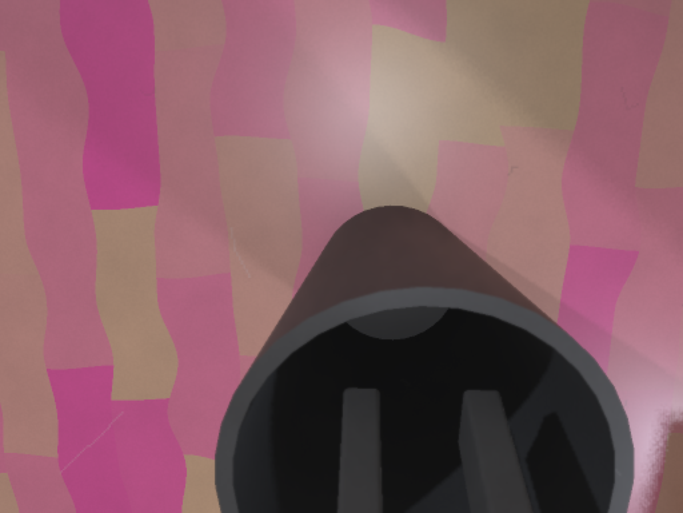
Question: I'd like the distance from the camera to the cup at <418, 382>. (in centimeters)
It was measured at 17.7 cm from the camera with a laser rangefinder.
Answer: 17.7 cm, as you mentioned.

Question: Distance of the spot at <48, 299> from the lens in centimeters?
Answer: That's 20.6 cm.

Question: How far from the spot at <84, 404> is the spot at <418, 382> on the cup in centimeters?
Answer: 12.1 cm

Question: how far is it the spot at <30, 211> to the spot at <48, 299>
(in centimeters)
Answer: It comes to 3 cm.

